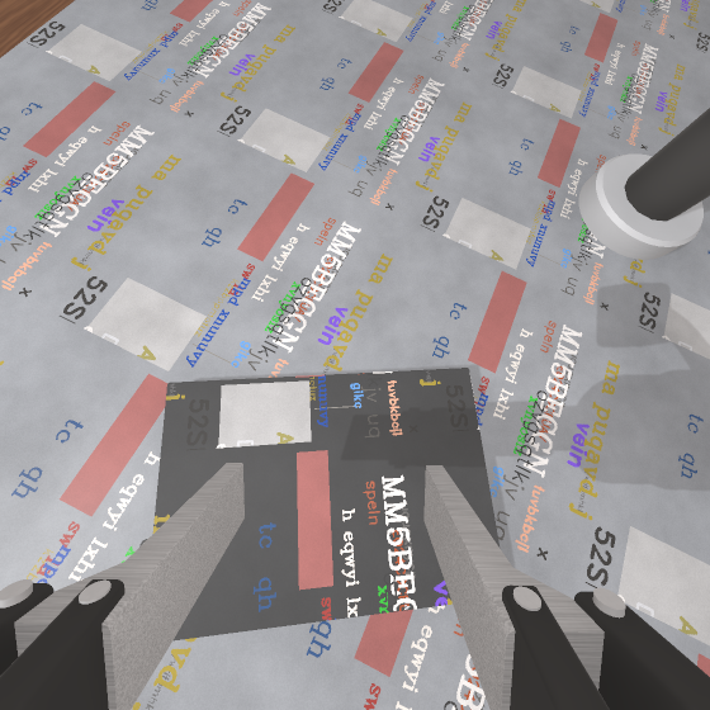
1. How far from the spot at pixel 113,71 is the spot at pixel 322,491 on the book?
about 37.3 cm
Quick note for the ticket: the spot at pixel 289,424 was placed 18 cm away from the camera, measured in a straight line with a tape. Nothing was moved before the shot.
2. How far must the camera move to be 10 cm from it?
8 cm
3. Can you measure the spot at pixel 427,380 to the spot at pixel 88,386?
about 21.7 cm
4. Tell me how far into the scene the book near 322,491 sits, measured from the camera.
about 17.2 cm
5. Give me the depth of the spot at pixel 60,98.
about 24.7 cm
